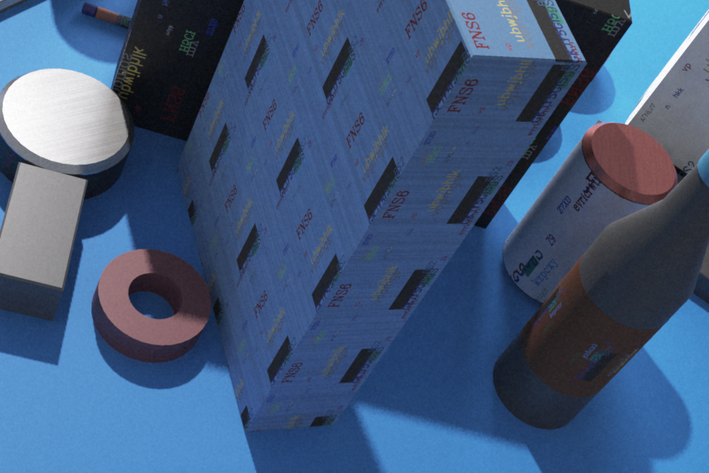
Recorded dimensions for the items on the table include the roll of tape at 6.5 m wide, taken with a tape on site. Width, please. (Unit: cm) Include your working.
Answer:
6.5 m can't be right, so I'll go by the picture.
Distance ≈ 74.7 cm
Edges: (99, 280), (201, 331)
Size in the image = √((201 − 99)² + (331 − 280)²) = 114 px
Focal length ≈ 1310 px
Physical size = distance × size in the image ÷ focal length = 74.7 × 114 ÷ 1310 = 6.5 cm
